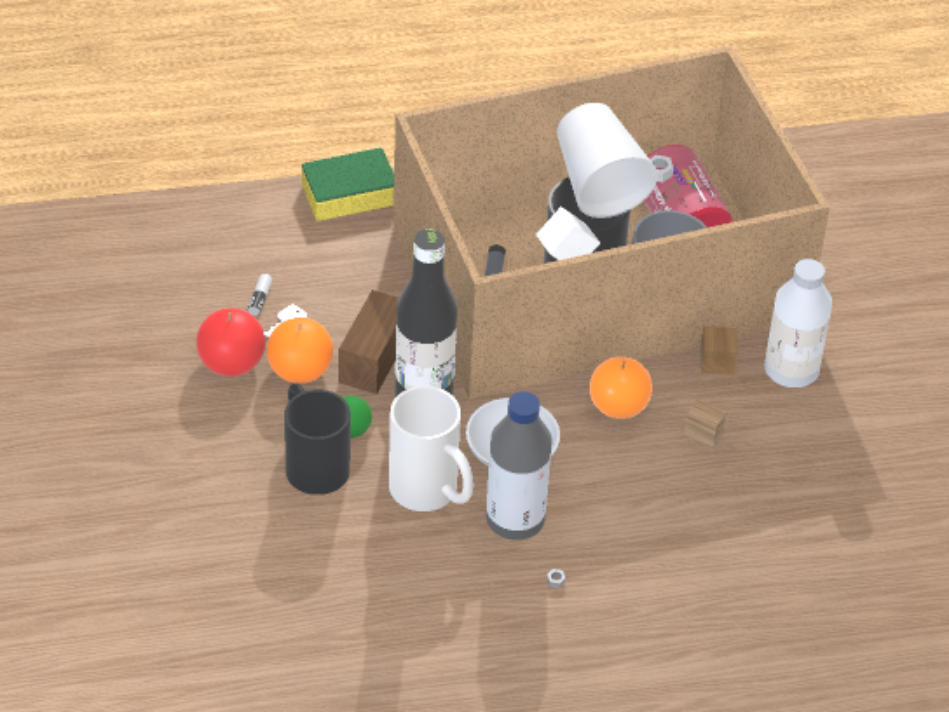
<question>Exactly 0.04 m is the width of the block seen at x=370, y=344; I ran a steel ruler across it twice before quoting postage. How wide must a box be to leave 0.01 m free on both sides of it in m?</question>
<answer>0.06</answer>
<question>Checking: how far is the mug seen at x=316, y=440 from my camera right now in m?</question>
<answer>1.96</answer>
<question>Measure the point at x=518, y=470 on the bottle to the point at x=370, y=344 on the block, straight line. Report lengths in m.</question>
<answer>0.2</answer>
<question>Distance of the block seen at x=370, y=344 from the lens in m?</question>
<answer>2.06</answer>
